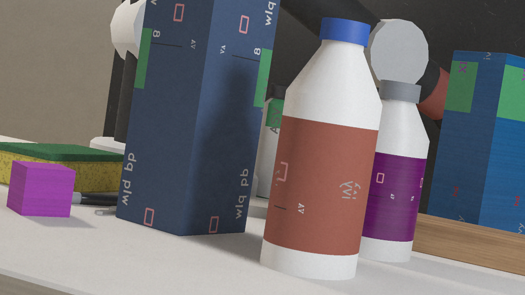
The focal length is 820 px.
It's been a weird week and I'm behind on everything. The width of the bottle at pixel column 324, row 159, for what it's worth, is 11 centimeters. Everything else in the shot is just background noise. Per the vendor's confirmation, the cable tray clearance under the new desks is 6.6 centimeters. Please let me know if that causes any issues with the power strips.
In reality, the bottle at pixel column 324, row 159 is 11 centimeters wide.
